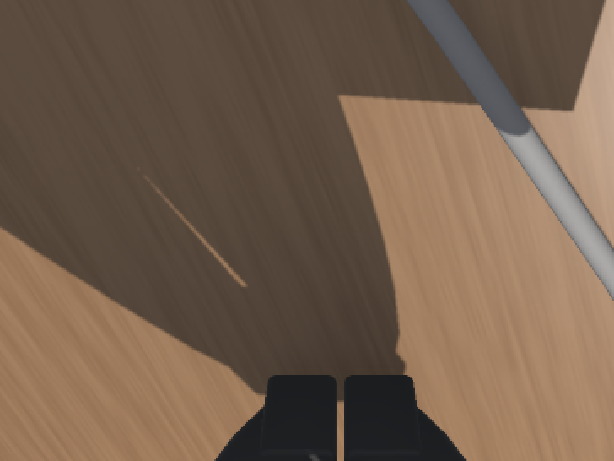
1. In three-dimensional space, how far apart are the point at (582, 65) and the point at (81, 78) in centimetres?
6.4 cm
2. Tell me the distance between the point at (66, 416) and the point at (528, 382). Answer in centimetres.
7.8 cm
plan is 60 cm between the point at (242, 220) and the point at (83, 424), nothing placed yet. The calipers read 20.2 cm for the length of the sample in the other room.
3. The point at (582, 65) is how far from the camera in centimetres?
11.1 cm
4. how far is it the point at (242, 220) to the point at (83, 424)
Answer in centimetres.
5.4 cm
